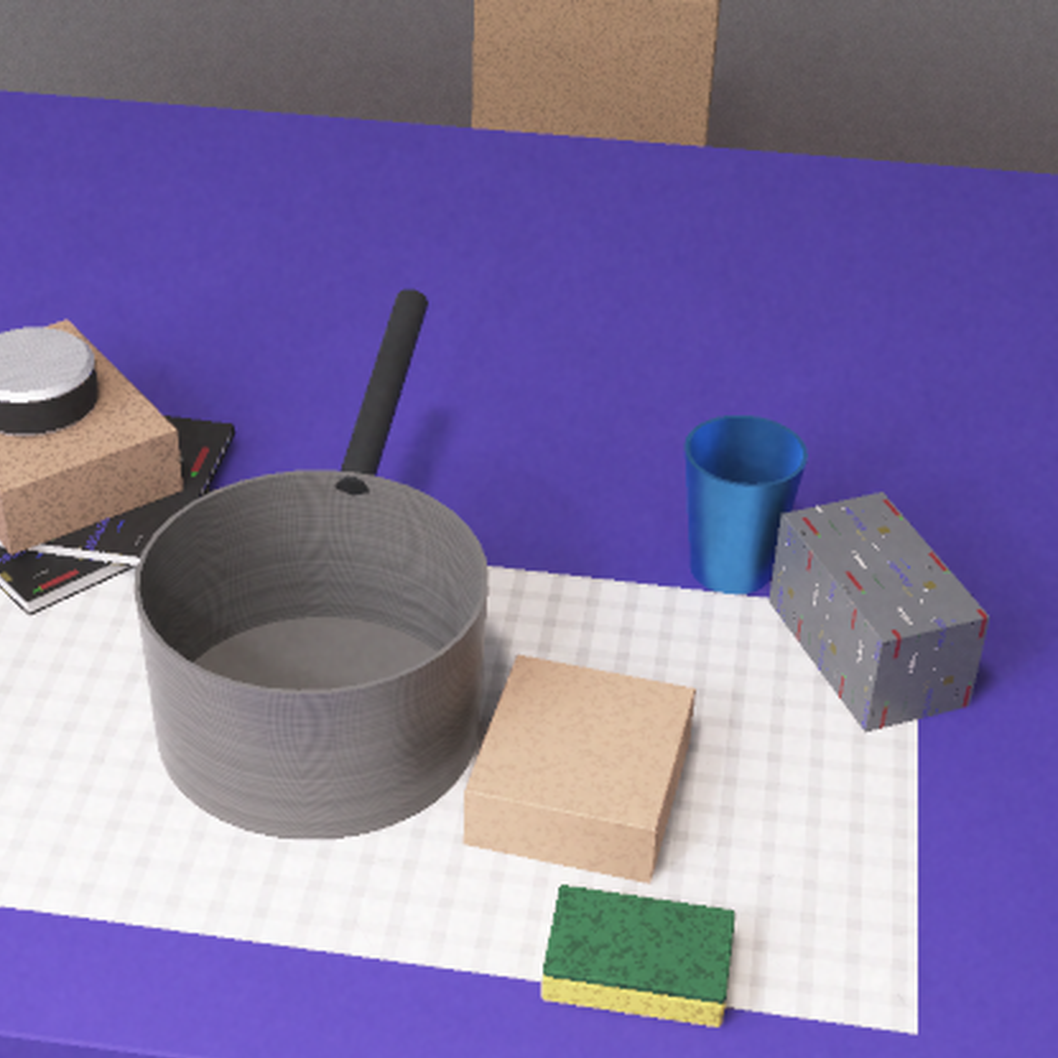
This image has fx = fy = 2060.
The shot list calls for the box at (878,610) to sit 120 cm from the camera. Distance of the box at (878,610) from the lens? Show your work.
Real size ≈ 15.1 cm
Opposite edges: (805, 510), (952, 709)
Size in pixels = √((952 - 805)² + (709 - 510)²) = 247 px
Distance from the camera = focal length × real size / size in pixels = 2060 × 15.1 / 247 = 125.9 cm
